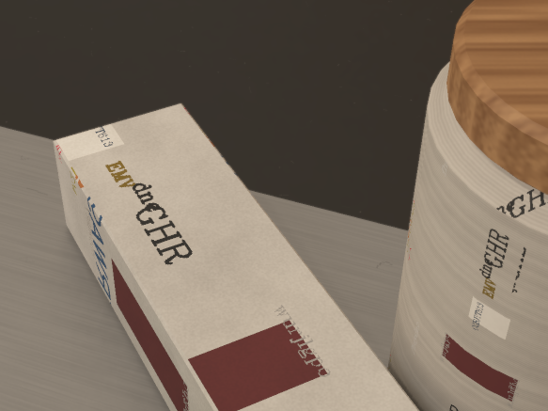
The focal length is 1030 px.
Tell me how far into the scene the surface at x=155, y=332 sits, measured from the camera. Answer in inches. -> 11.3 inches, roughly.
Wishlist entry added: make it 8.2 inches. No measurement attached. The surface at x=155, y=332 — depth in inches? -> The depth is 11.3 inches.
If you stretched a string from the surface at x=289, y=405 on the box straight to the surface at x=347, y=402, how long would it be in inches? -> About 0.6 inches.
